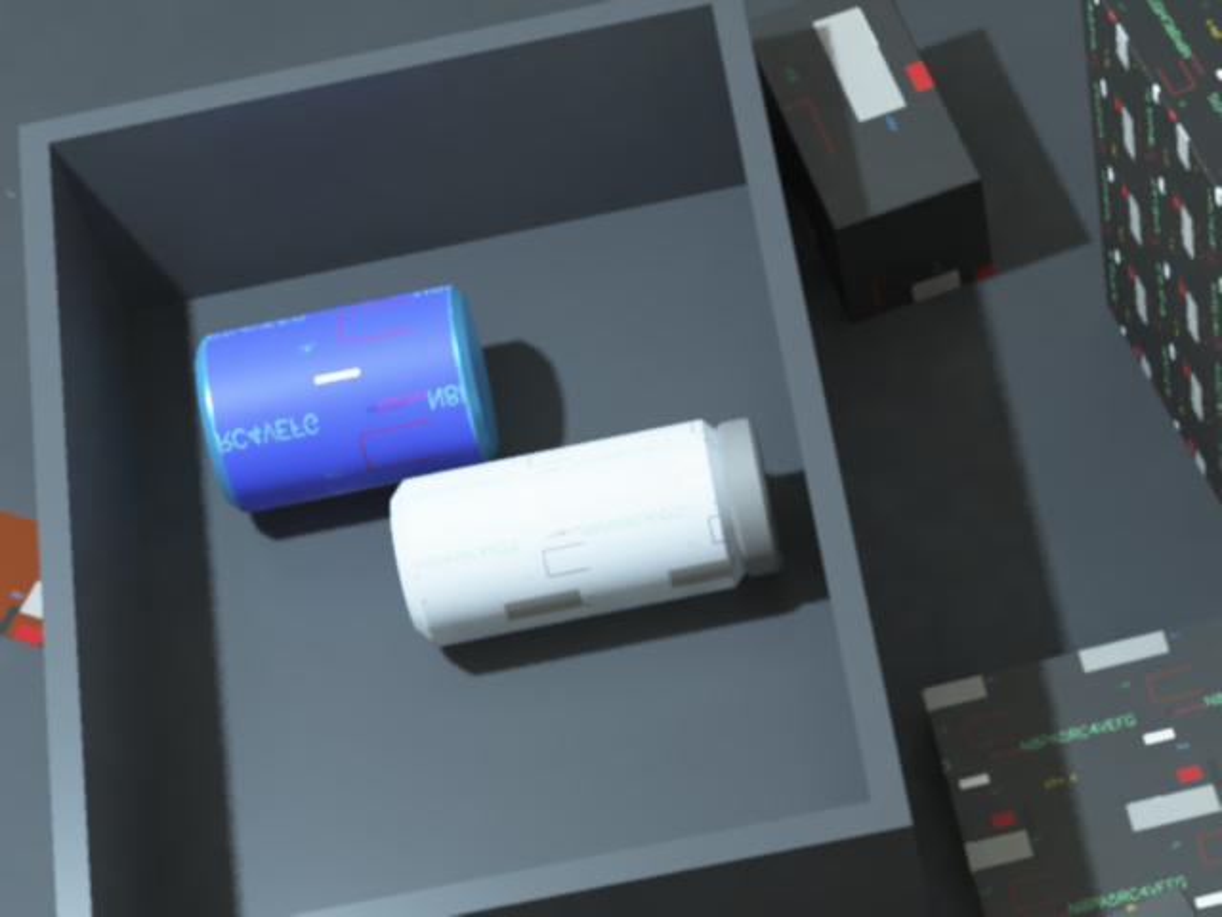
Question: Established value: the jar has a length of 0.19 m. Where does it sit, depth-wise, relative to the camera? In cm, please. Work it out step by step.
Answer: Physical span ≈ 19.0 cm, as given
Edge pixels: (399, 568), (767, 493)
Apparent span = √((767 - 399)² + (568 - 493)²) = 376 px
Focal length ≈ 3700 px
Distance = focal length × physical span / apparent span = 3700 × 19.0 / 376 = 187.0 cm
